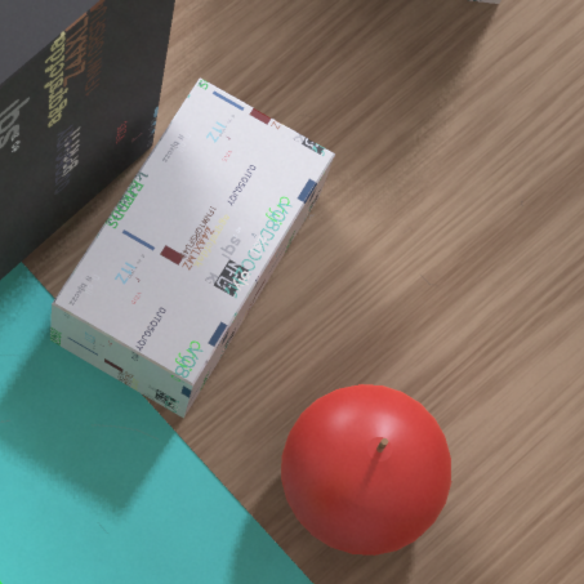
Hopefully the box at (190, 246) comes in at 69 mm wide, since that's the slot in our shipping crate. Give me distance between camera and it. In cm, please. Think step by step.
True span ≈ 6.3 cm
Endpoints: (118, 202), (261, 289)
Apparent span = √((261 - 118)² + (289 - 202)²) = 167 px
Focal length ≈ 1940 px
Distance = focal length × true span / apparent span = 1940 × 6.3 / 167 = 73.2 cm
